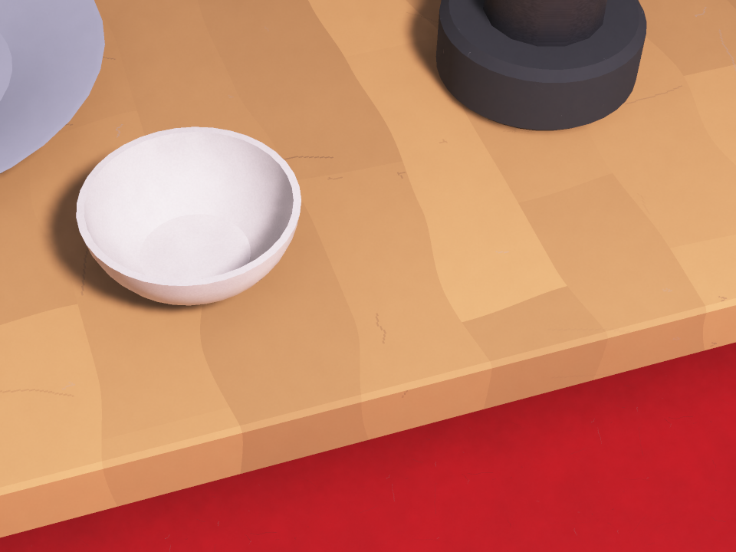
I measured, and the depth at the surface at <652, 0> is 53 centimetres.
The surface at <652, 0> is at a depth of 53 centimetres.
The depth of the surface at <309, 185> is 46 centimetres.
